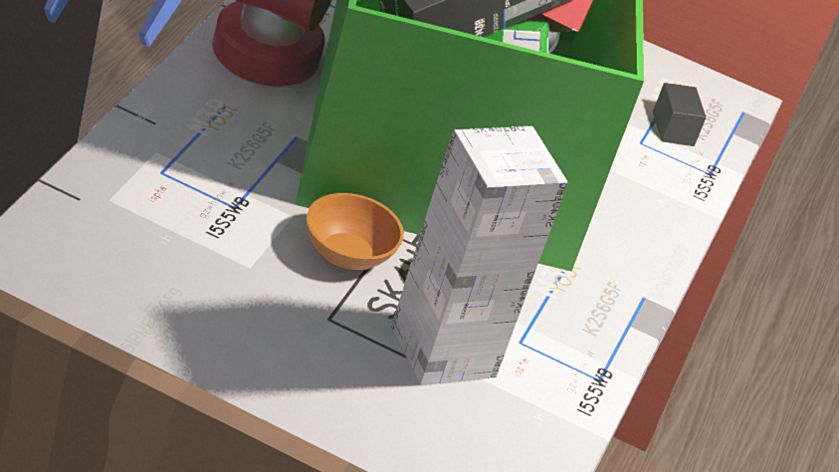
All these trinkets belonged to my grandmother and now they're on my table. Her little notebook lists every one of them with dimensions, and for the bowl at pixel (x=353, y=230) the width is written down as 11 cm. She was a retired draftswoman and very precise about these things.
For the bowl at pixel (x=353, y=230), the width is 11 cm.
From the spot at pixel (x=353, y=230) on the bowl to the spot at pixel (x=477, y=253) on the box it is 31 cm.
